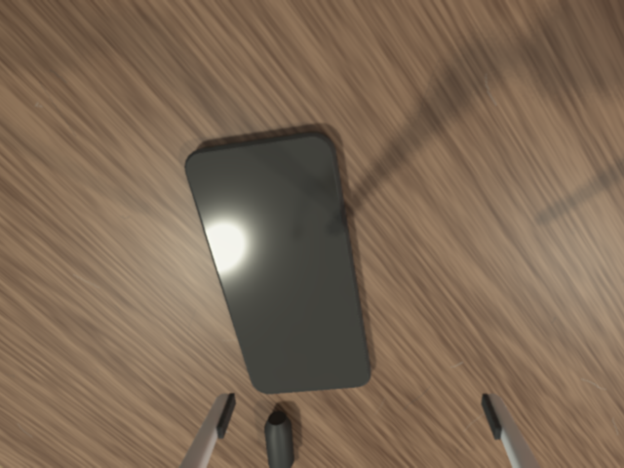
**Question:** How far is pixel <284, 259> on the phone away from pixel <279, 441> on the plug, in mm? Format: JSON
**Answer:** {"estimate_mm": 119}

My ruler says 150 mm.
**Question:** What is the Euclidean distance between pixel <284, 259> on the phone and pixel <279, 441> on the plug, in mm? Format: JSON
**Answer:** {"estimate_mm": 150}

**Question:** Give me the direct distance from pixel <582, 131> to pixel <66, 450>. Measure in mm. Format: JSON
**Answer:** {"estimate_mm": 471}

